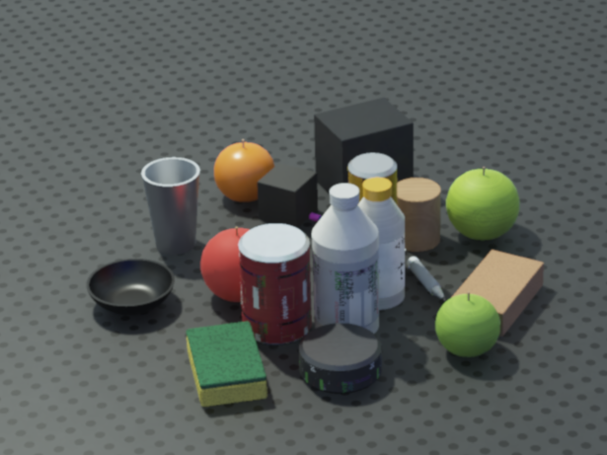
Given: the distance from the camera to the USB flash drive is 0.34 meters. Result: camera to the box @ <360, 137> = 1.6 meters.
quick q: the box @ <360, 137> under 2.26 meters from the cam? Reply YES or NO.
YES
